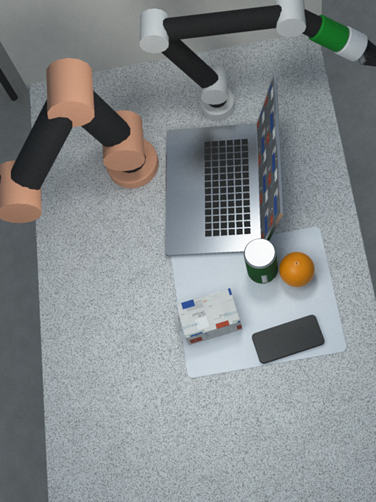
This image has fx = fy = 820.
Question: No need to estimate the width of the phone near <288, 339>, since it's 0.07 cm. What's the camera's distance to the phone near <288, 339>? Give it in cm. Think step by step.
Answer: 0.07 cm can't be right, so I'll go by the picture.
Physical size ≈ 7.5 cm
Opposite edges: (283, 323), (293, 354)
Size in the image = √((293 - 283)² + (354 - 323)²) = 33 px
Depth = focal length × physical size / size in the image = 820 × 7.5 / 33 = 186.4 cm
